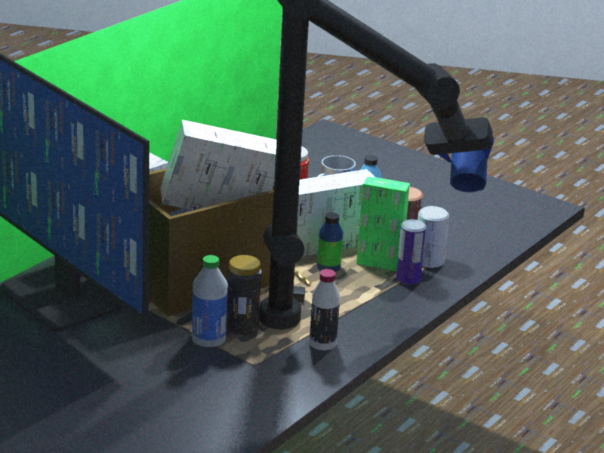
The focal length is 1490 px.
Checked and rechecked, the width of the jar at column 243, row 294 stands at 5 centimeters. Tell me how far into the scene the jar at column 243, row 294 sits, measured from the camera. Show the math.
Real size = 5.0 cm (your figure)
Opposite edges: (227, 294), (260, 295)
Size in pixels = √((260 - 227)² + (295 - 294)²) = 33 px
Depth = focal length × real size / size in pixels = 1490 × 5.0 / 33 = 225.8 cm
